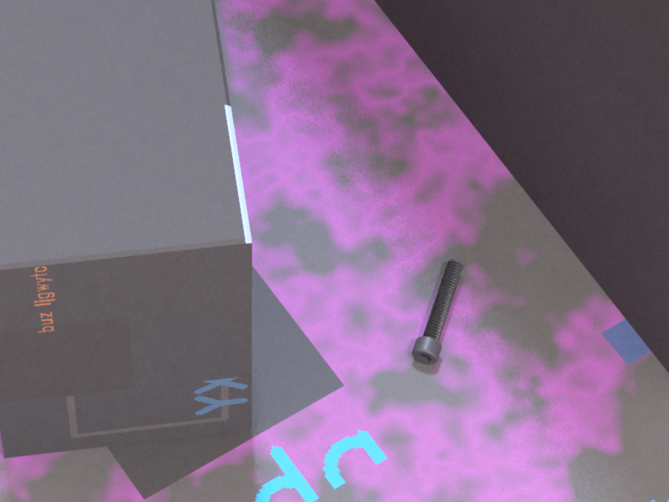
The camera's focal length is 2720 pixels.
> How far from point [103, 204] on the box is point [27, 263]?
0.8 inches.
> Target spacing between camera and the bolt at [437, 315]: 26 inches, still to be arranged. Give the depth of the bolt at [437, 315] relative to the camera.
24.7 inches.
